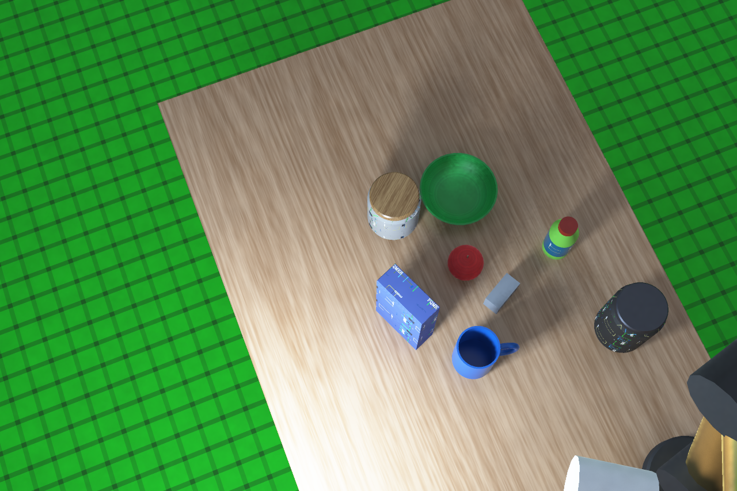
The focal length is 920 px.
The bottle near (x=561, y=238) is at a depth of 5 feet.
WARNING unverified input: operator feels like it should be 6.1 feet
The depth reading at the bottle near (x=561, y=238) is 5 feet.
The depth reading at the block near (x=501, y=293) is 5 feet.
